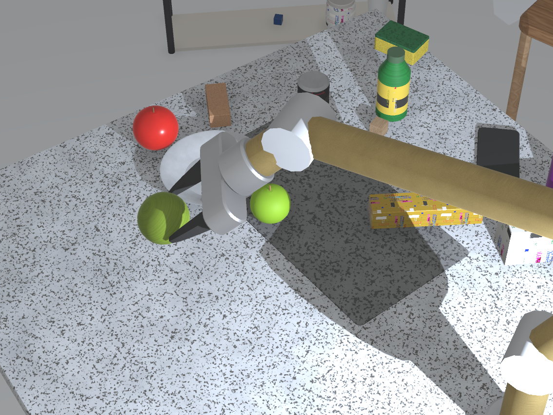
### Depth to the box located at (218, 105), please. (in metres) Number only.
1.9

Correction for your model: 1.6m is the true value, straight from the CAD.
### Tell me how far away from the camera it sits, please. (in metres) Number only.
1.6

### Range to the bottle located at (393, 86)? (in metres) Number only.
1.6

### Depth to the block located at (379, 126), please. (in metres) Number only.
1.6

